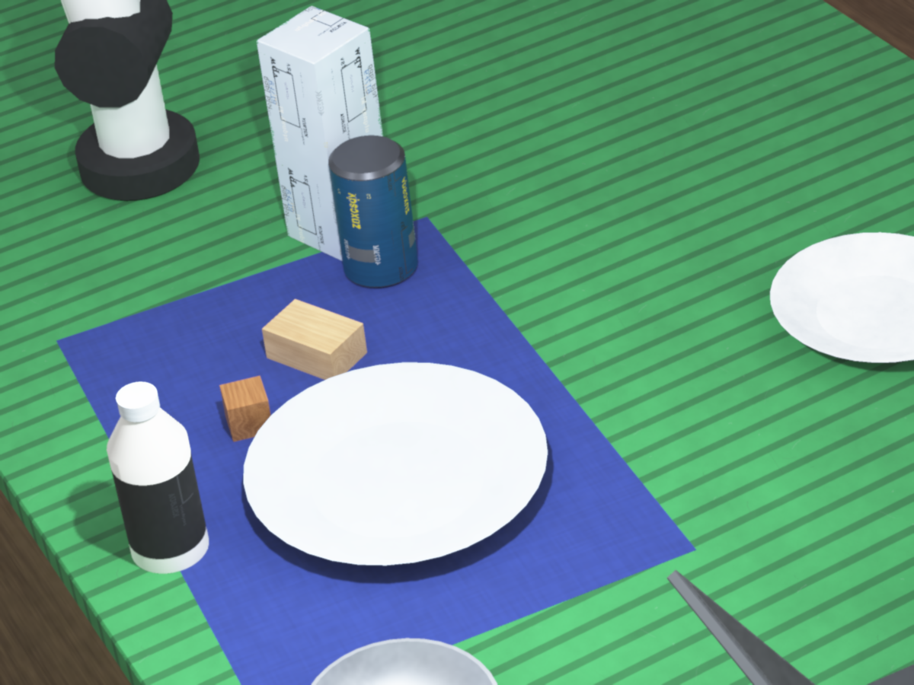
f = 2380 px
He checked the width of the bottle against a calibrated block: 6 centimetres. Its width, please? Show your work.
Real size ≈ 6.0 cm (from the question)
So the width is 6.0 cm.
